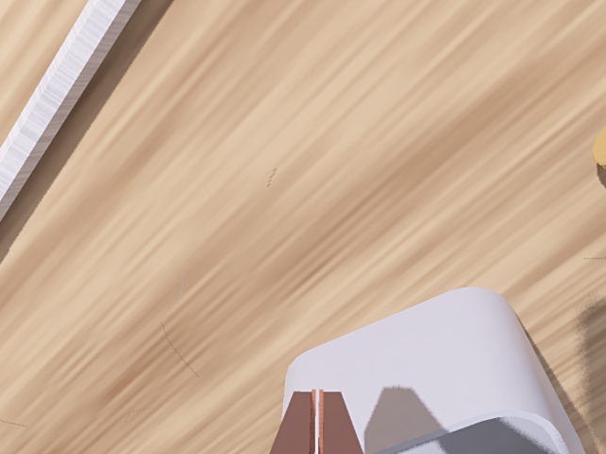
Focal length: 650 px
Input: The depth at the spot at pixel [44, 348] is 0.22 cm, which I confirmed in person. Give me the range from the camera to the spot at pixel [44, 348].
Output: That 0.22 cm doesn't fit this picture. I'd estimate 0.218 m.
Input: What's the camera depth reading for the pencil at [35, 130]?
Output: 0.168 m
